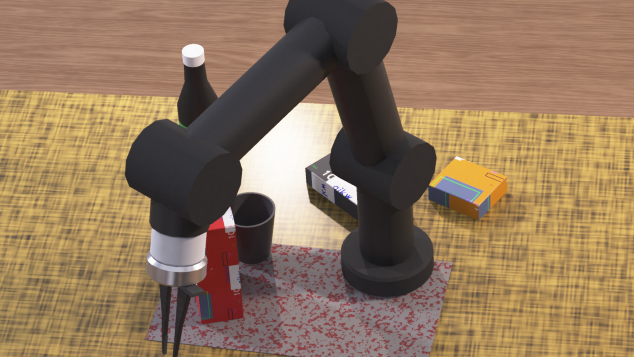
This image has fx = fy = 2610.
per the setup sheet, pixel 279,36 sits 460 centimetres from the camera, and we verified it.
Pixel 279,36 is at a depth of 460 centimetres.
